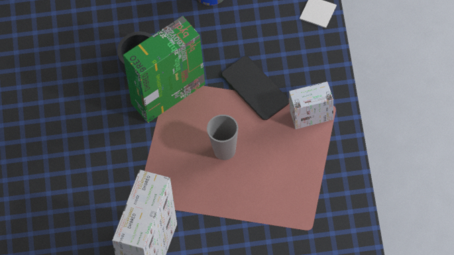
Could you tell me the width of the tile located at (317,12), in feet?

0.2 ft.

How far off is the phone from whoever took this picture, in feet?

15.3 ft.

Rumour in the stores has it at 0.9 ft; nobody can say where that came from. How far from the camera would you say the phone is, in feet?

15.3 ft.

